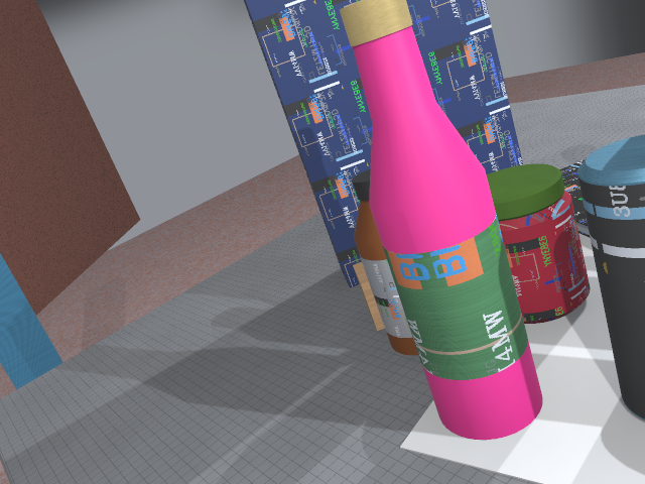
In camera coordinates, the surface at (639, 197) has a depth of 0.232 m.
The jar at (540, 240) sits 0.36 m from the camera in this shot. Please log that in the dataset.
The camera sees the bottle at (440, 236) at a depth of 0.267 m.
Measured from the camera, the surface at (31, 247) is 3.687 m away.
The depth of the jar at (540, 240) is 0.36 m.
